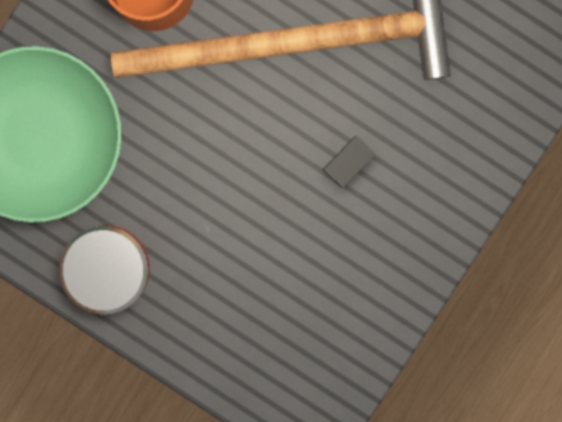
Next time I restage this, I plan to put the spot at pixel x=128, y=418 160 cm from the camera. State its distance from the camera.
223 cm
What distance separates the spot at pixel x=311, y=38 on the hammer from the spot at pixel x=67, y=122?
25 cm
